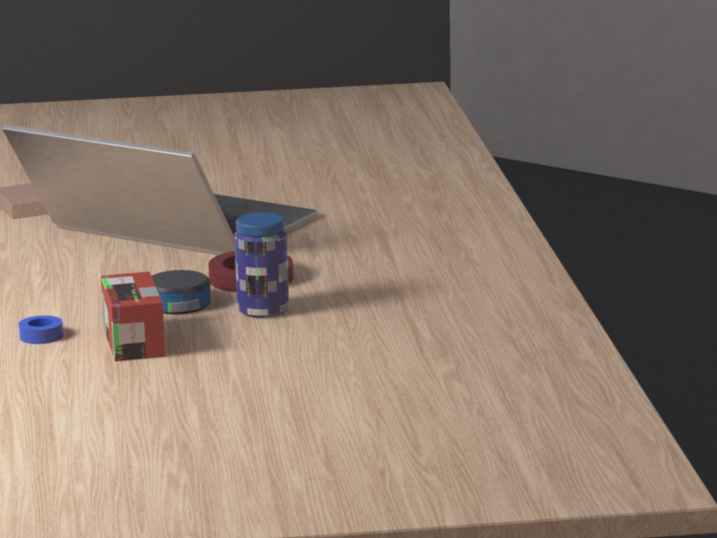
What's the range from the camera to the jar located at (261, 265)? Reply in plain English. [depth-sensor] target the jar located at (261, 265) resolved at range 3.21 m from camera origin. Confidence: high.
According to the information above, 3.21 m.
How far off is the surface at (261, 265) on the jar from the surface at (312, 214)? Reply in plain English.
It comes to 0.43 m.
